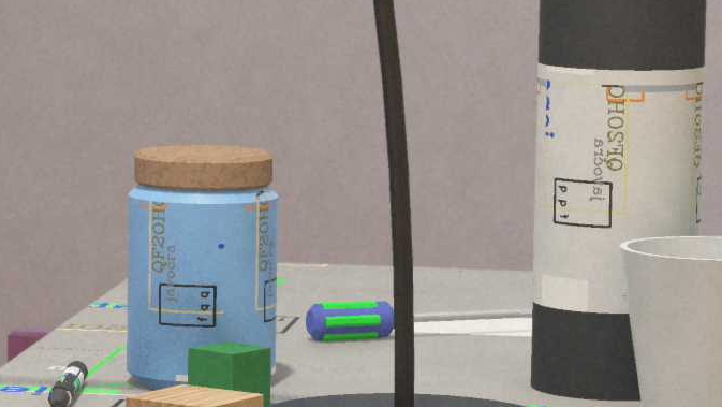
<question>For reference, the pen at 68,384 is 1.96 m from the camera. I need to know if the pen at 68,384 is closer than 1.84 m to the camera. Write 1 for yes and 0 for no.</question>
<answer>0</answer>
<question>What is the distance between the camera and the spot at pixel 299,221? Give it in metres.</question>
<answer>5.56</answer>
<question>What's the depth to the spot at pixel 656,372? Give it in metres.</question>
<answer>1.93</answer>
